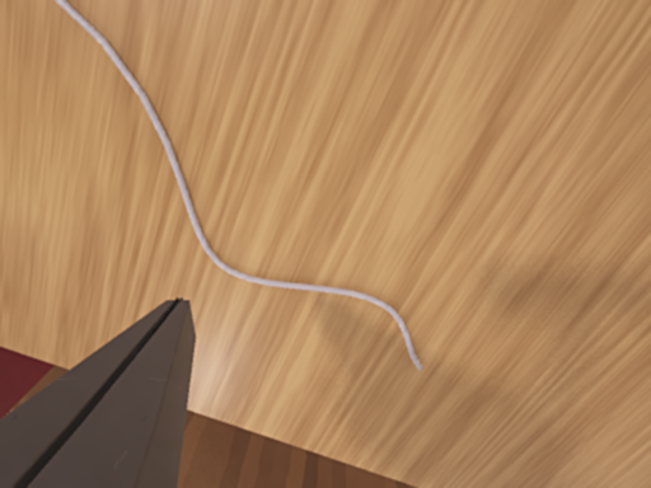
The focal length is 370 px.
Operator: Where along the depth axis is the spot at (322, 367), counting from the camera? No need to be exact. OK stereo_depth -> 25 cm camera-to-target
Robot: 25 cm
